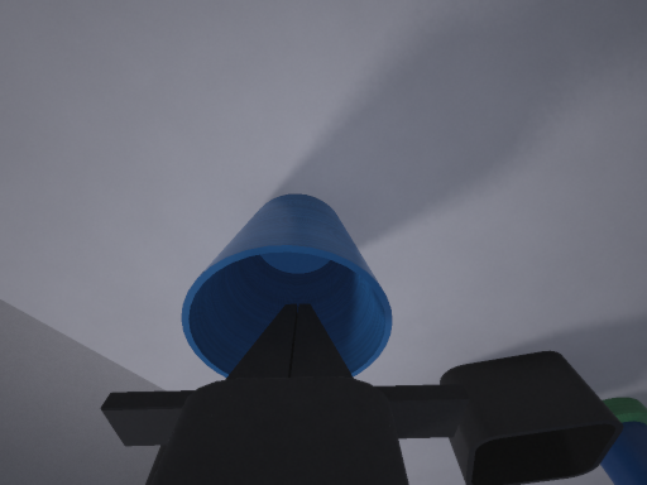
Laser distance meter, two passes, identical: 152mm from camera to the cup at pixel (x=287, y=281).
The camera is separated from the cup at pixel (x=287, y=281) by 152mm.
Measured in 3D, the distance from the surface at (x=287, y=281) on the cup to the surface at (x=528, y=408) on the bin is 172mm.
